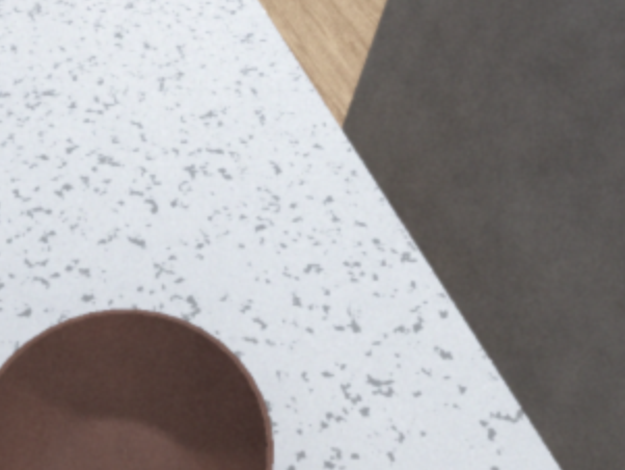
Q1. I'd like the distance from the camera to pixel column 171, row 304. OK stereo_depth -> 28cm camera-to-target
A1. 28cm

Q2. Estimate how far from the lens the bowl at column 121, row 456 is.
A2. approx. 21.2cm

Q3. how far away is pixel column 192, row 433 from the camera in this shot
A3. approx. 22.7cm

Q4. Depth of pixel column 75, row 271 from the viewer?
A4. approx. 27.8cm

